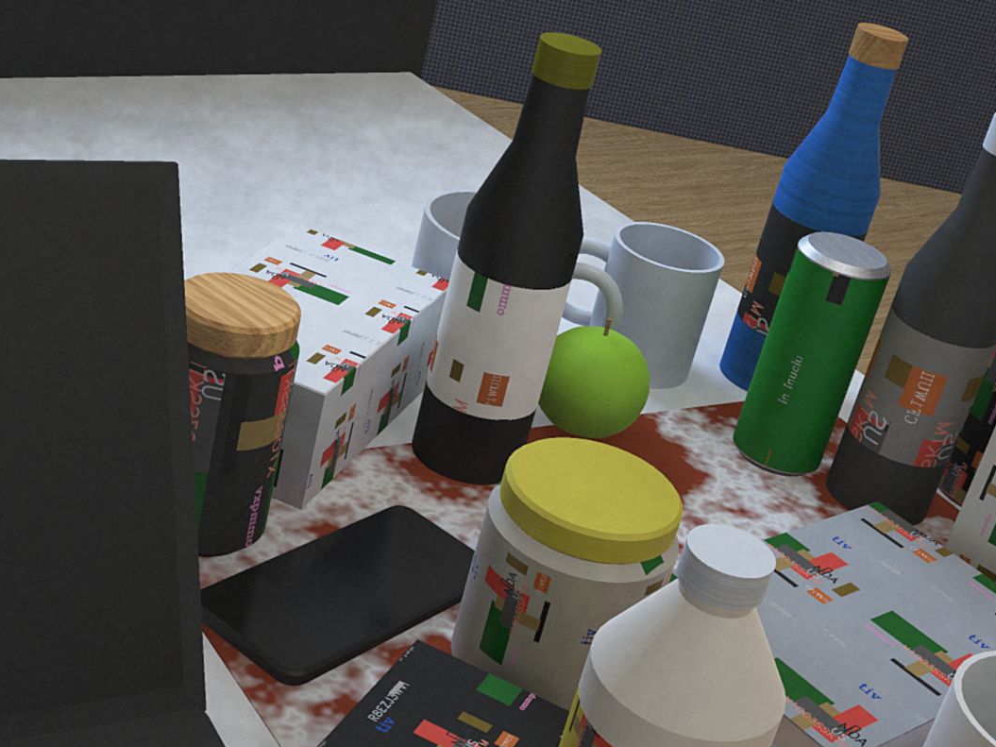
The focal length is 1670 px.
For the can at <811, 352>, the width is 0.05 m.
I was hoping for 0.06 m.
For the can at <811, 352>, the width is 0.05 m.
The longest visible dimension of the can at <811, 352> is 0.14 m.
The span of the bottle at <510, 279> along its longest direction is 0.24 m.
